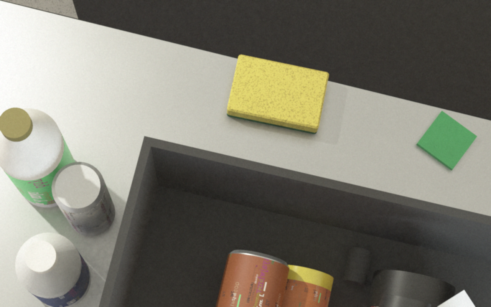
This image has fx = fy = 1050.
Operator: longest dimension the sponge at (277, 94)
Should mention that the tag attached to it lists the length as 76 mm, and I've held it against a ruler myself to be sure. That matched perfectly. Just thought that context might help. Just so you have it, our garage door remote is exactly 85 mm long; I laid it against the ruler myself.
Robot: 76 mm
